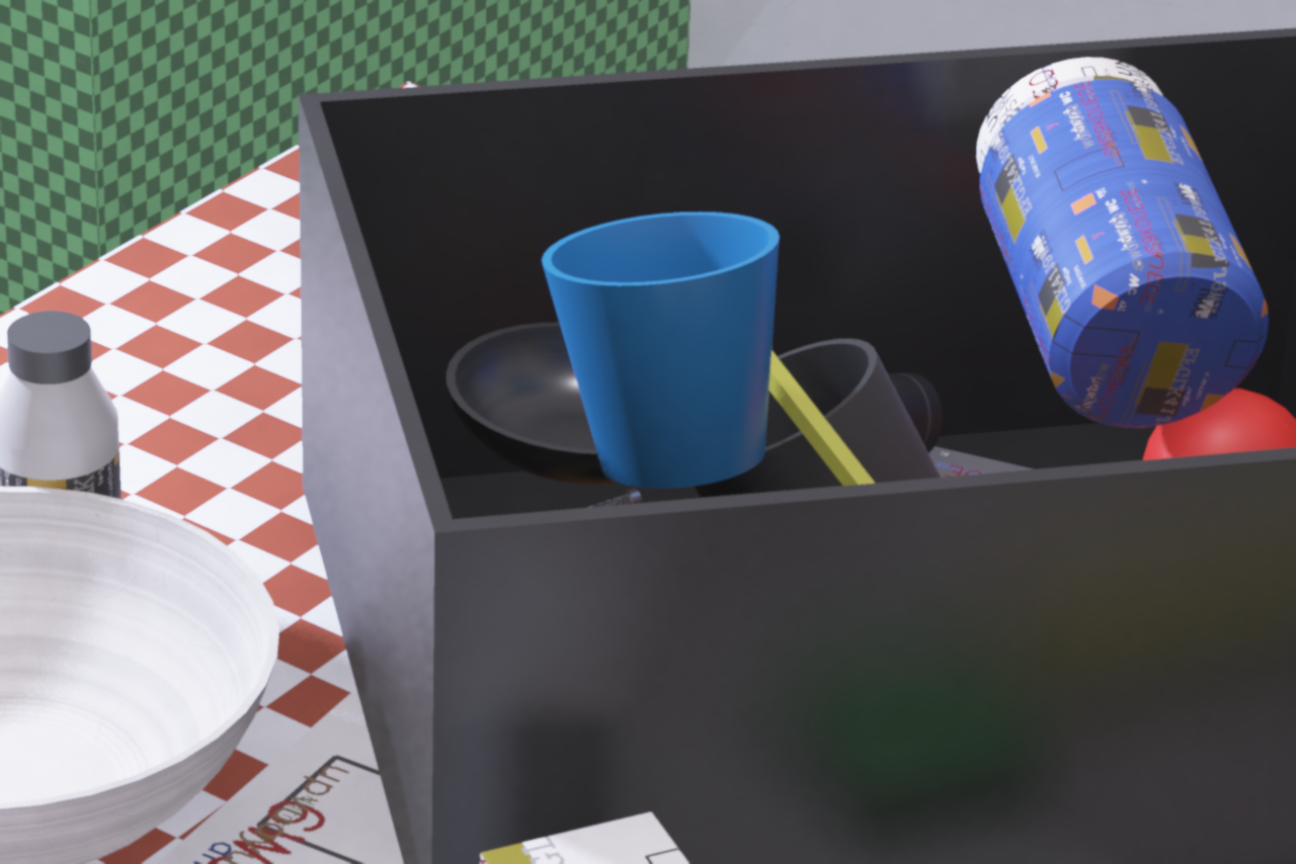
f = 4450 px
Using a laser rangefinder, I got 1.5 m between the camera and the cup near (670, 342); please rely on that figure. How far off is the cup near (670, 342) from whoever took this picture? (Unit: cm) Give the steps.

Distance from the camera ≈ 150.0 cm (from the question)
Answer: 150.0 cm
